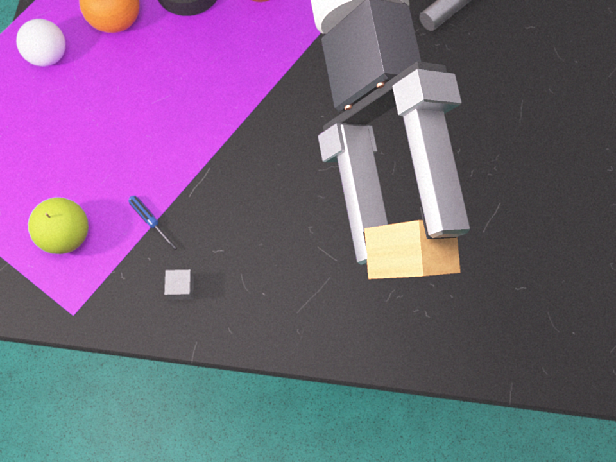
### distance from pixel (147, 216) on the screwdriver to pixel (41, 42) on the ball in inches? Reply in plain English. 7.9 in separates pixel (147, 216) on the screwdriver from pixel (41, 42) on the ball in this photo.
7.9 in

